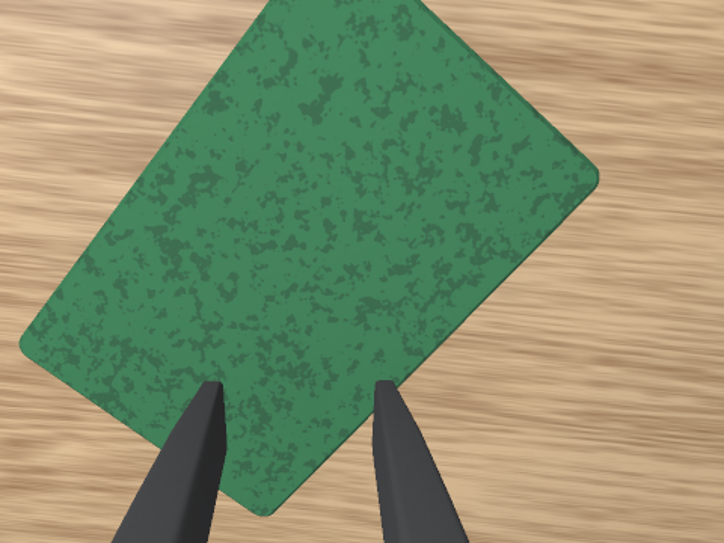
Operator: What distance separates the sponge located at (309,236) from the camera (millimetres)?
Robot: Estimated at 117 millimetres.
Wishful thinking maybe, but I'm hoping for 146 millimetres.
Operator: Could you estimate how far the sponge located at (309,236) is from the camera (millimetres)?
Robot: Somewhere near 117 millimetres.
